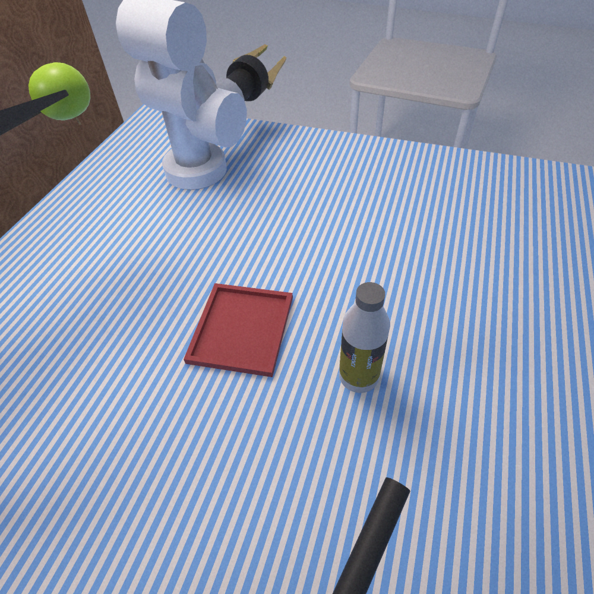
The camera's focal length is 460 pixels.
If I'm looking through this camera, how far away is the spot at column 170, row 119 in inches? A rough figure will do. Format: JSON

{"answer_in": 31}

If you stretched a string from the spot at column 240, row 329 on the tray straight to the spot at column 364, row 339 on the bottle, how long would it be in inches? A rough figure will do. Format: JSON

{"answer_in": 9}

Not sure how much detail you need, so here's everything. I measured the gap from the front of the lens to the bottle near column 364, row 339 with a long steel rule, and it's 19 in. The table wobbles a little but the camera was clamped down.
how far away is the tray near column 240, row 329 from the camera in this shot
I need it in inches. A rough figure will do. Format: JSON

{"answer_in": 25}

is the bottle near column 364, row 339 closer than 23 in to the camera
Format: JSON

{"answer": true}

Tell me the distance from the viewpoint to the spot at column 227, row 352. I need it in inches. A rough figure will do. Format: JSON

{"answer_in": 24}

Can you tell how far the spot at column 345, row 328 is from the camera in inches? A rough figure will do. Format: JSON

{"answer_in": 19}

